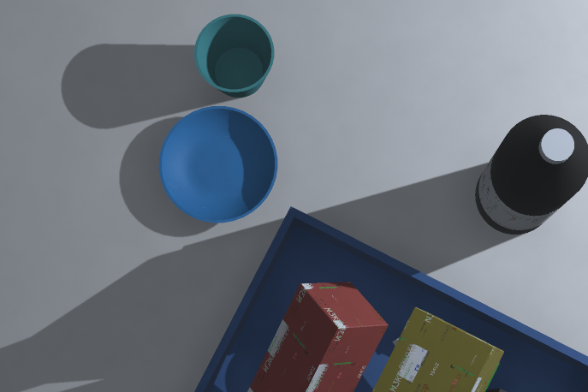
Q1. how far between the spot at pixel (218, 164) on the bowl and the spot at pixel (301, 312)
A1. Approximately 0.25 m.

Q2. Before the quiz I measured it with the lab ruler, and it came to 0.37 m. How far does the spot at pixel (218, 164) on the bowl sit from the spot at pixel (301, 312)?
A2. I get 0.37 m.

